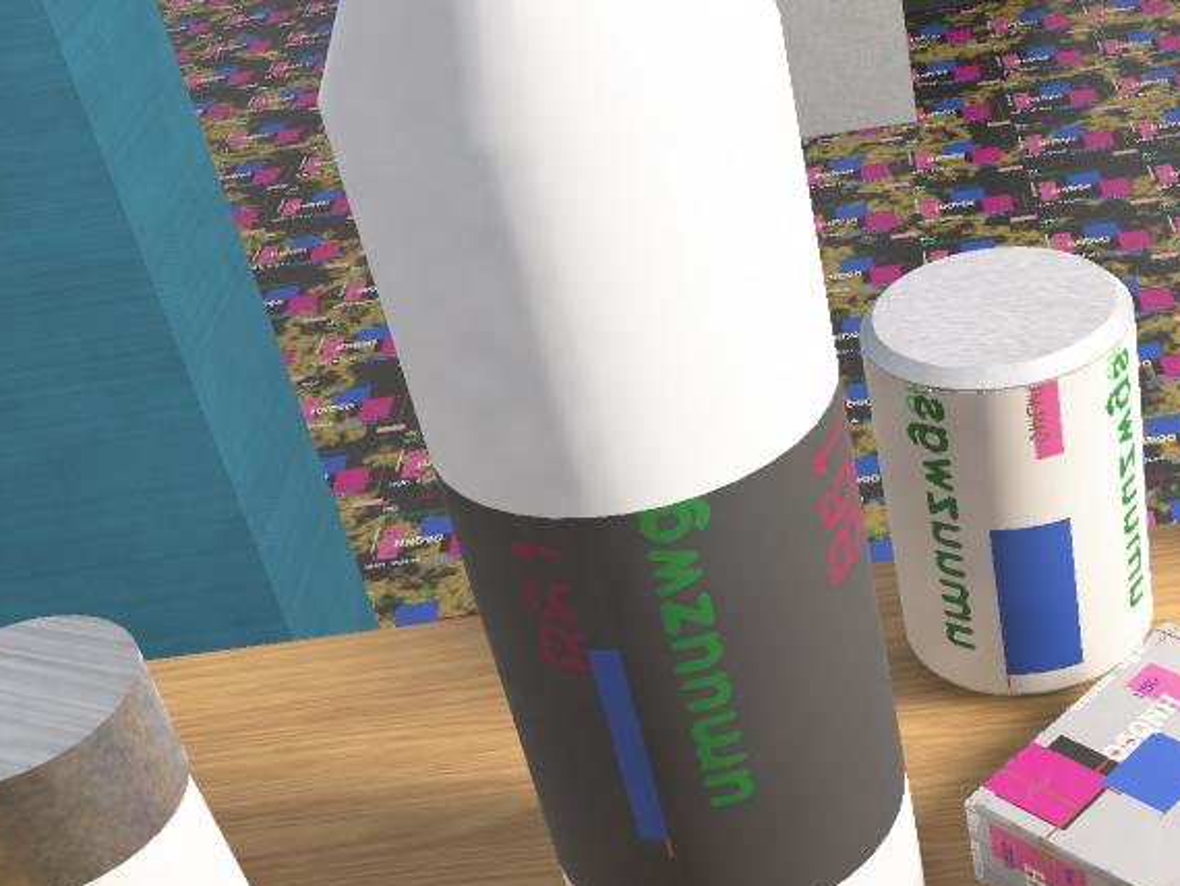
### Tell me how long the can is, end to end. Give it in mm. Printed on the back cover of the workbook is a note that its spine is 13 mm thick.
roughly 125 mm

